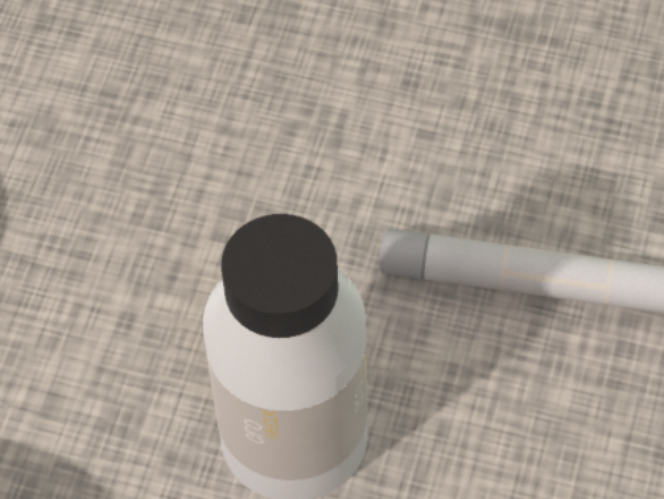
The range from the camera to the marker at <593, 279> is 24.6 inches.
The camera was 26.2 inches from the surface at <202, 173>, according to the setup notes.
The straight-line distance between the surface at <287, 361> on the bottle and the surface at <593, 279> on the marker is 5 inches.
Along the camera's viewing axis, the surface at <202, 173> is 26.2 inches out.
